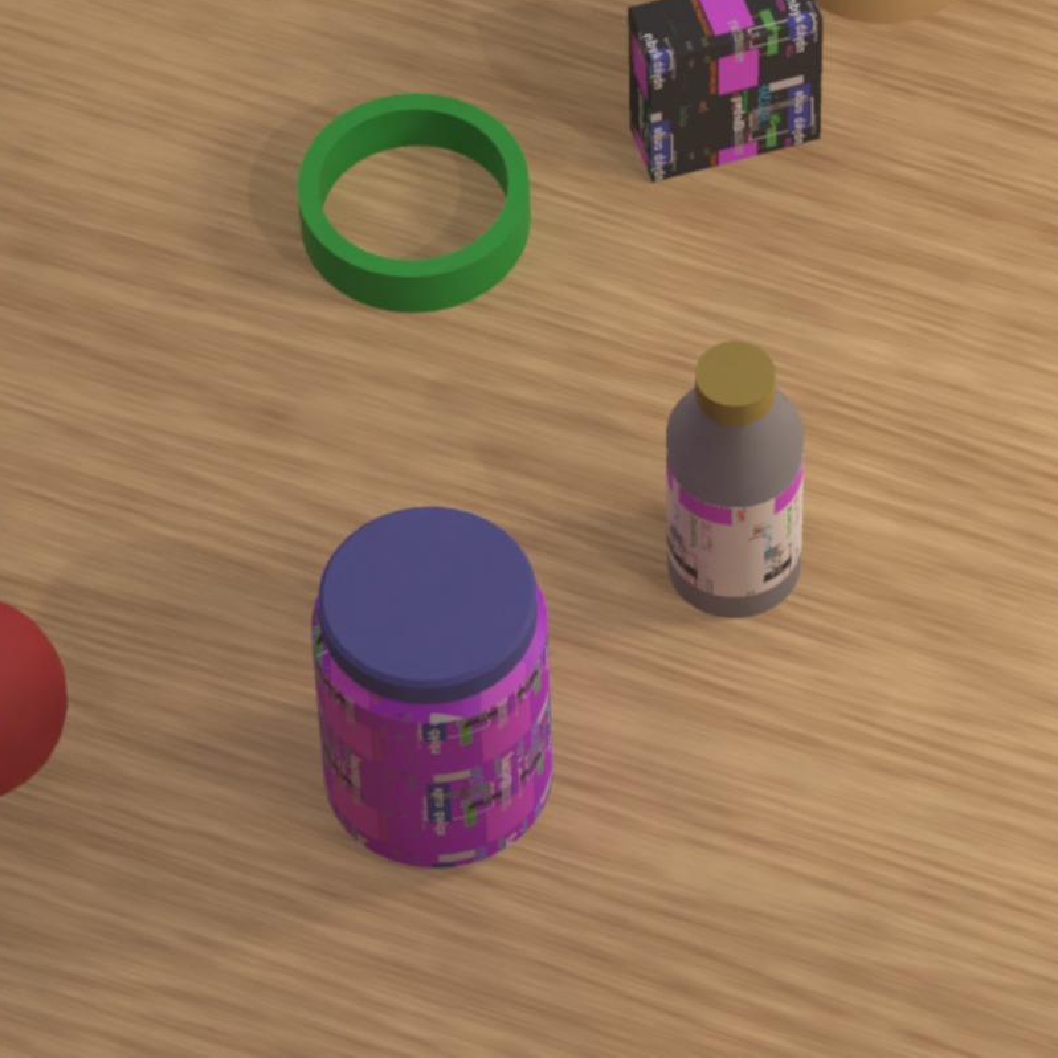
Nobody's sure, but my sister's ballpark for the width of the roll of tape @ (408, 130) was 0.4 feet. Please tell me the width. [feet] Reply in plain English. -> Width-wise, the roll of tape @ (408, 130) comes in at 0.3 feet.
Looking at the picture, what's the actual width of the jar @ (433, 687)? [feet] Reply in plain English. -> The physical width of the jar @ (433, 687) comes out to 0.3 feet.
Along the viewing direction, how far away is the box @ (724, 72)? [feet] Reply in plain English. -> The z-distance from the camera to the box @ (724, 72) is 8.7 feet.
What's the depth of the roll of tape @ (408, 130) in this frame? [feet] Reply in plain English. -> The roll of tape @ (408, 130) has a depth from the camera of 8.8 feet.
